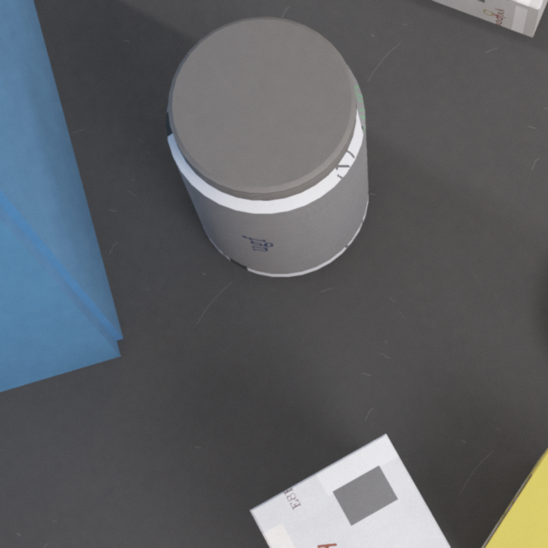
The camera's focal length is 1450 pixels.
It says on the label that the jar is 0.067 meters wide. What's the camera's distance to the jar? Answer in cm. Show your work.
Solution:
True size = 6.7 cm (from the question)
Edge pixels: (171, 151), (366, 142)
Size in the image = sqrt((366 - 171)**2 + (151 - 142)**2) = 195 px
Distance = focal length * true size / size in the image = 1450 * 6.7 / 195 = 49.8 cm
